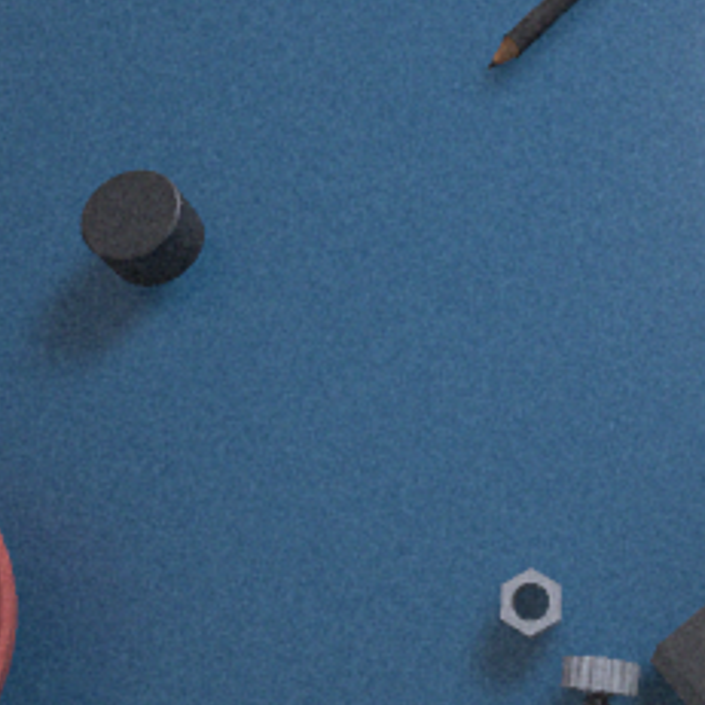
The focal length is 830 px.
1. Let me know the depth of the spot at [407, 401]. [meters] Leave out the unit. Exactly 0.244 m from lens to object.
0.244
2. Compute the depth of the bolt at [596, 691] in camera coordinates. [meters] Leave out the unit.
0.182
